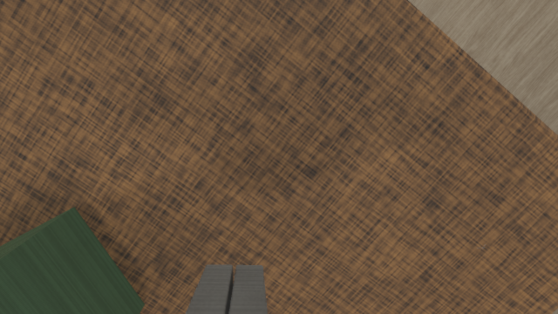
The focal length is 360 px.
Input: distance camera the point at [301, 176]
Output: 0.175 meters
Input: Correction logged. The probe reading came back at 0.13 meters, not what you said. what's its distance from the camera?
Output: 0.13 meters
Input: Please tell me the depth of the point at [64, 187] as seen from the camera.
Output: 0.131 meters
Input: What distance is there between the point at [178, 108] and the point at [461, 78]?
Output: 0.097 meters
